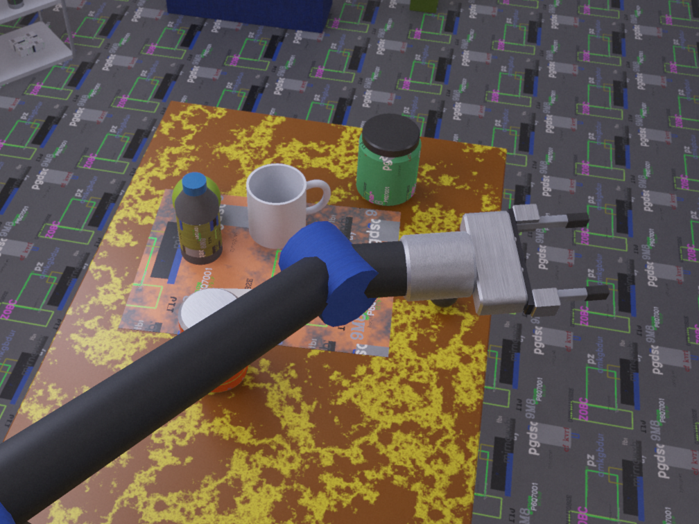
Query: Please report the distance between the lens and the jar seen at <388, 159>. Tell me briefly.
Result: Estimated at 123.4cm.
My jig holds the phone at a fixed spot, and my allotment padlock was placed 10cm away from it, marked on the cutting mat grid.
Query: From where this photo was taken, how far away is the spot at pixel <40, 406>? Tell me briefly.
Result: Somewhere near 105.6cm.
